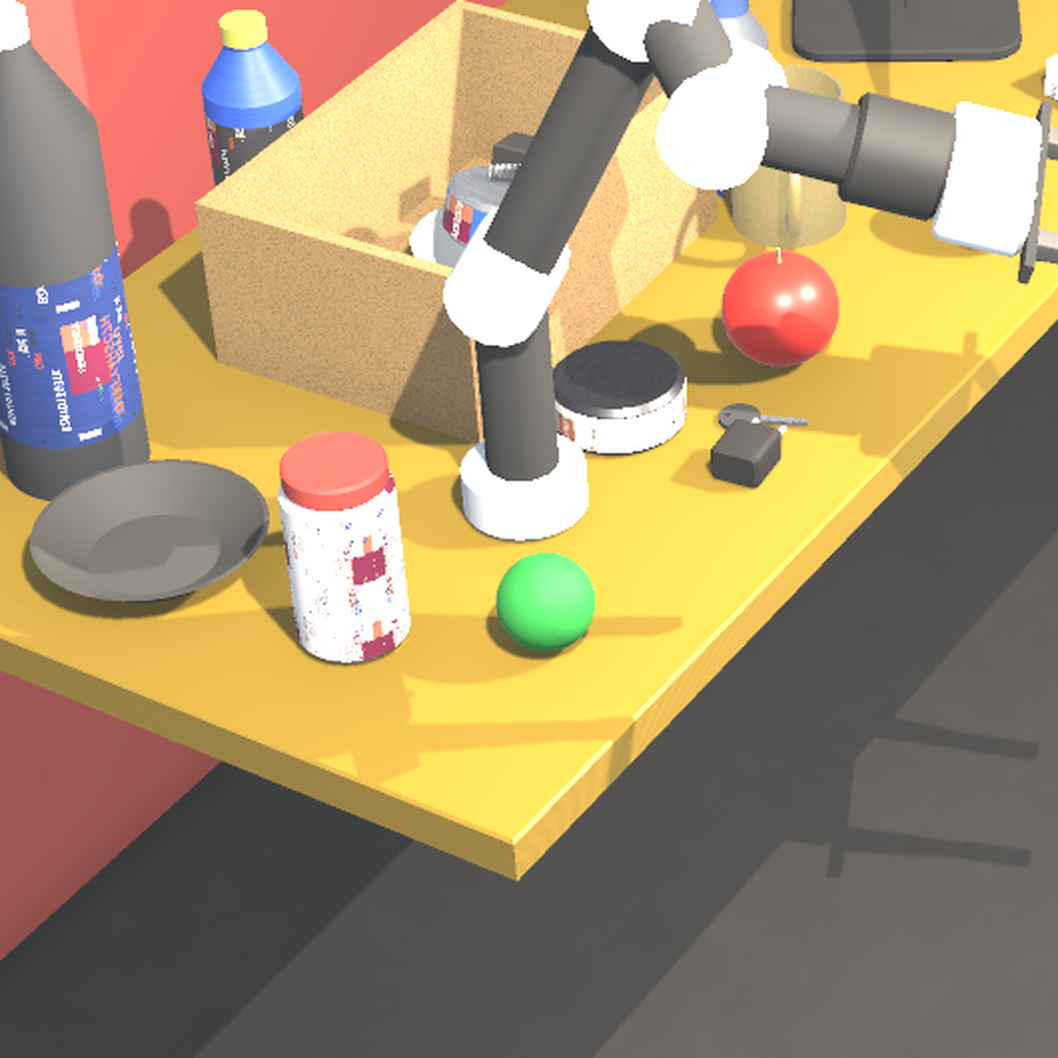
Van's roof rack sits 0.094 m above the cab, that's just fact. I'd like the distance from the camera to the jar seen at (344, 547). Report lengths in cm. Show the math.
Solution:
Real span ~ 6.4 cm
Endpoints: (286, 555), (400, 539)
Span in the image = sqrt((400 - 286)**2 + (555 - 539)**2) = 115 px
Focal length ~ 3400 px
Depth = focal length * real span / span in the image = 3400 * 6.4 / 115 = 189.2 cm
